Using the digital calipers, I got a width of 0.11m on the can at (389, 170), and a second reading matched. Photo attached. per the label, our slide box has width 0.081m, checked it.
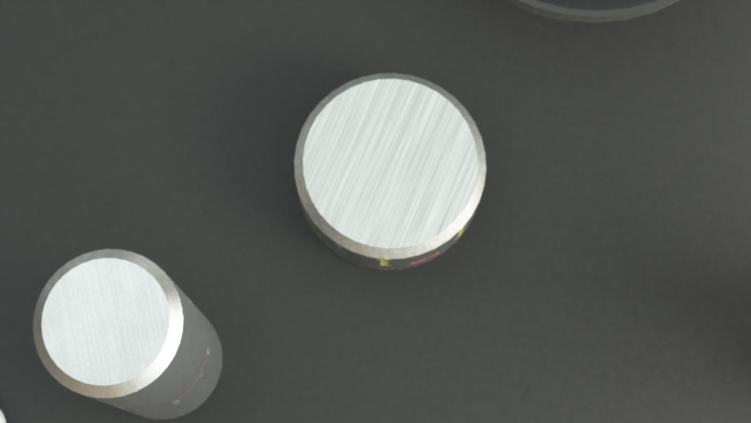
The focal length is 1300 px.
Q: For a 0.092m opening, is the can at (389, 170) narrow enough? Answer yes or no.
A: No
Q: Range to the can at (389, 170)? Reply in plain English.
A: 0.743m from the camera.
